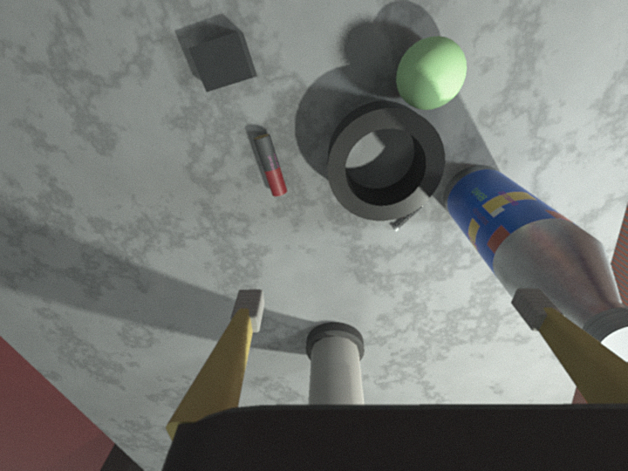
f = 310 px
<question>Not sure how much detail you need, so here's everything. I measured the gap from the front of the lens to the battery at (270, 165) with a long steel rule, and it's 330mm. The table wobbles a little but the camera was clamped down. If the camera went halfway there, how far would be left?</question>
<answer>165mm</answer>
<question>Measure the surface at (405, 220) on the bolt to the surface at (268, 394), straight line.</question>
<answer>421mm</answer>
